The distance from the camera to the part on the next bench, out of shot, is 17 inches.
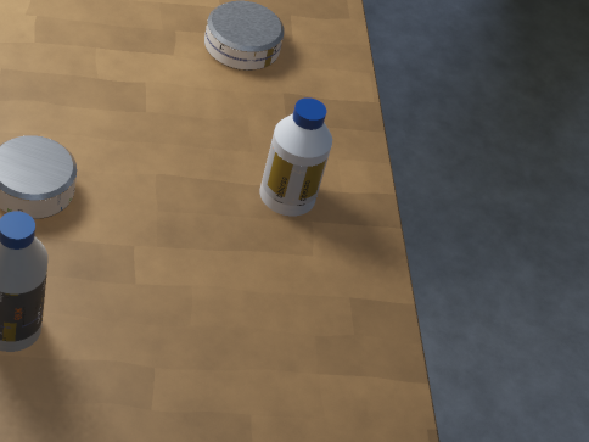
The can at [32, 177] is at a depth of 50 inches.
